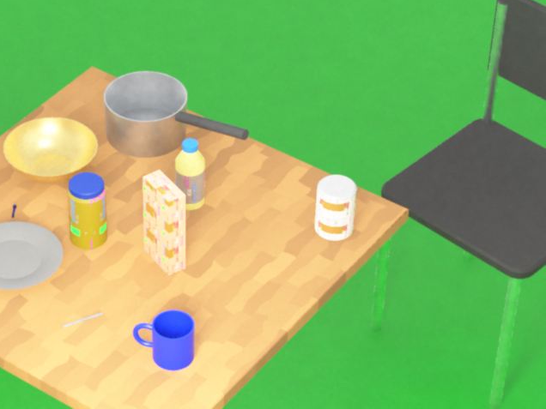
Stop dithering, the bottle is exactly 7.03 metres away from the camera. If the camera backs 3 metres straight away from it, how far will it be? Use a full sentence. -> That comes to 10.03 metres.
